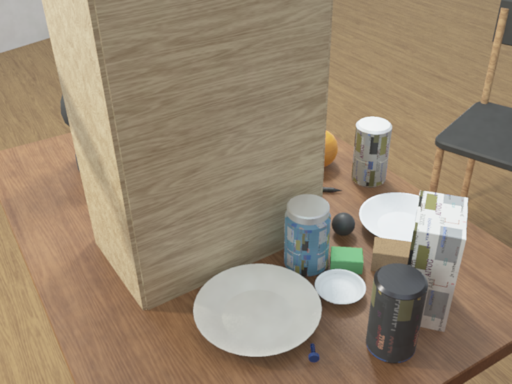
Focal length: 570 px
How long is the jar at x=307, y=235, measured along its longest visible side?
Along its longest axis, the jar at x=307, y=235 measures 12.7cm.
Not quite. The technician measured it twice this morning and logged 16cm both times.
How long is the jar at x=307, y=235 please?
The longest visible dimension of the jar at x=307, y=235 is 16cm.
